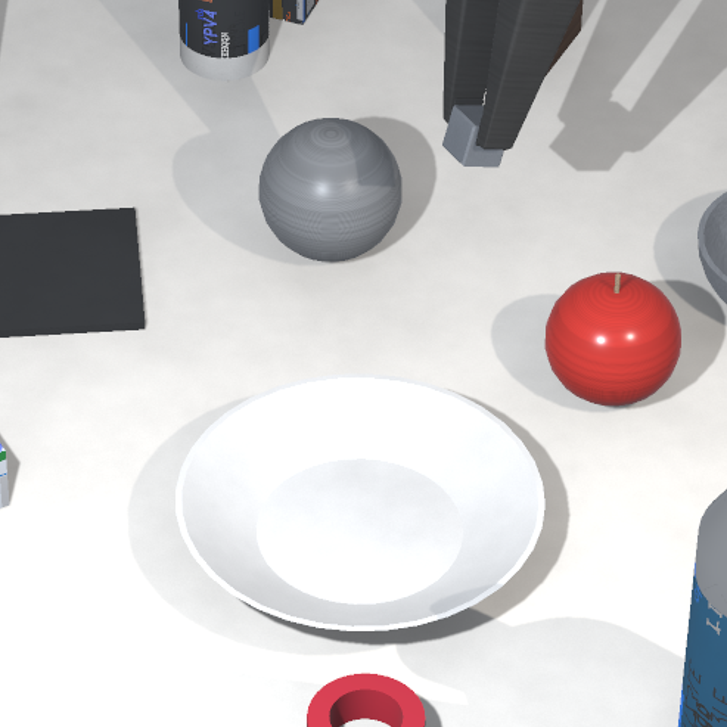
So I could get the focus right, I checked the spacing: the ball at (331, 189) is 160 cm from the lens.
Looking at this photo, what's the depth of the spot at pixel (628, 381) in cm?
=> 155
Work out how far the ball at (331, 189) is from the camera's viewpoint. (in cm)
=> 160
